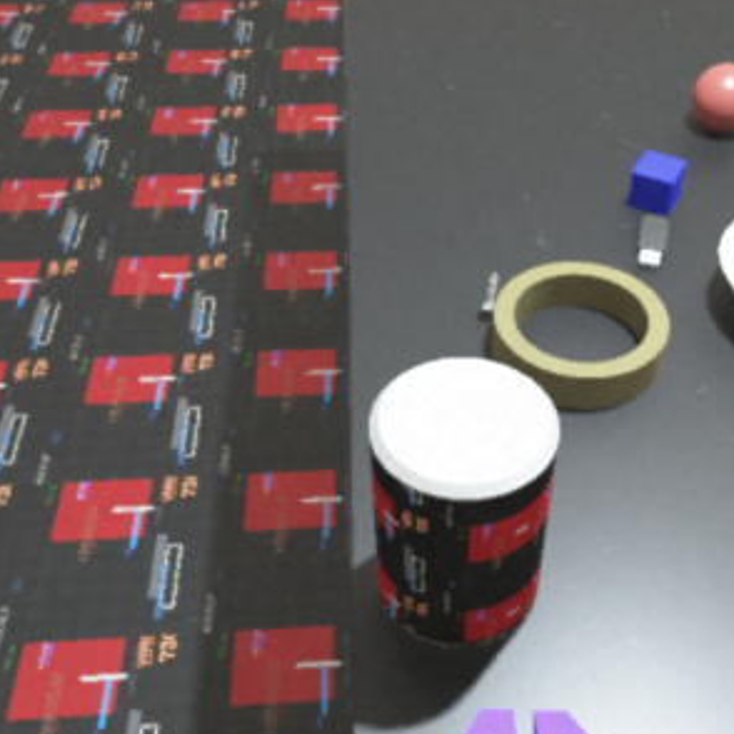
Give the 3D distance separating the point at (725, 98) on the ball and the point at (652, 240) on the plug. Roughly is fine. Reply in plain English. As the crow flies, the point at (725, 98) on the ball to the point at (652, 240) on the plug is 15 centimeters.
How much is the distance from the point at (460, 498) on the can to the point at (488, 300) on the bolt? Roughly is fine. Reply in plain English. The point at (460, 498) on the can and the point at (488, 300) on the bolt are 25 centimeters apart.
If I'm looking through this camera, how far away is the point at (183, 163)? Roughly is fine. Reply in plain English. The camera sees the point at (183, 163) at a depth of 187 centimeters.
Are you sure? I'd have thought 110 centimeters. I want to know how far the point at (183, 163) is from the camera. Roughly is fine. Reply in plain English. The camera is separated from the point at (183, 163) by 187 centimeters.
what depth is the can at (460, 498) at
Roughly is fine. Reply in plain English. Measured from the camera, the can at (460, 498) is 37 centimeters away.
